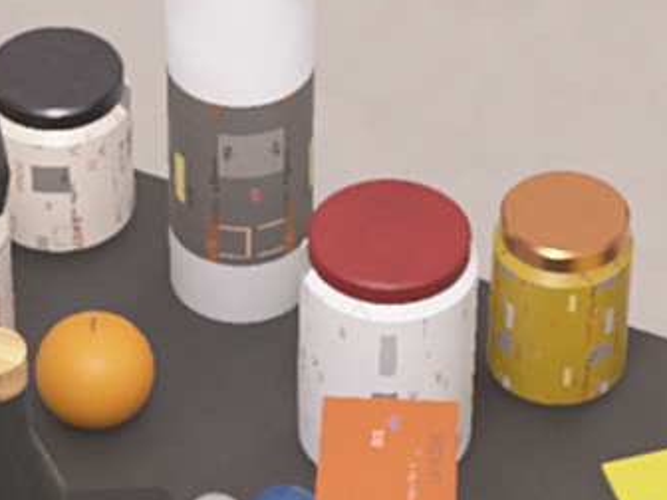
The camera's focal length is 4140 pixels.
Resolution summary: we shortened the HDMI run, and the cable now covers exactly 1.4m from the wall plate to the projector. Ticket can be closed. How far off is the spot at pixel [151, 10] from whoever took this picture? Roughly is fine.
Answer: 3.5m.
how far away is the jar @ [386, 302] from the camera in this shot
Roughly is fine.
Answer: 2m.
